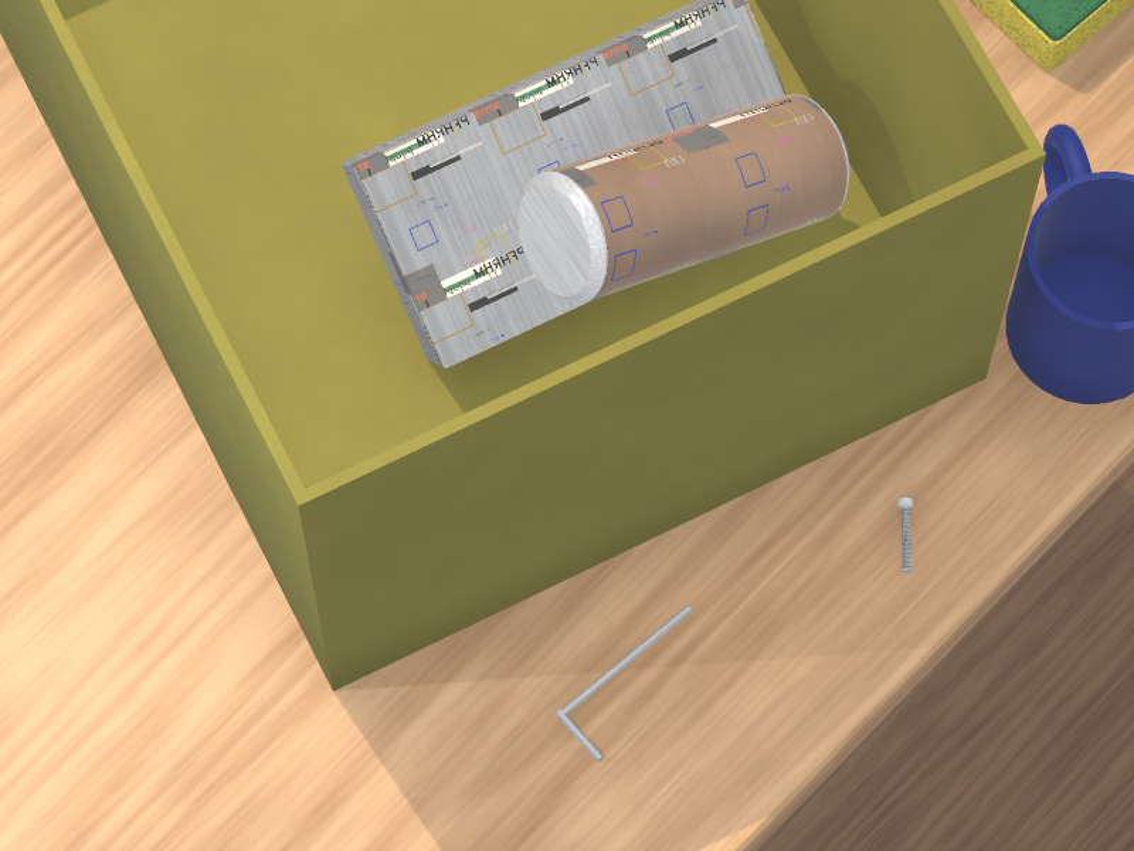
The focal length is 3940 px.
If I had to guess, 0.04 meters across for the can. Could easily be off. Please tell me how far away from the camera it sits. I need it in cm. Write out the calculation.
Real size ≈ 5.2 cm
Endpoints: (662, 133), (705, 260)
Apparent size = √((705 - 662)² + (260 - 133)²) = 134 px
Distance = focal length · real size / apparent size = 3940 · 5.2 / 134 = 152.9 cm
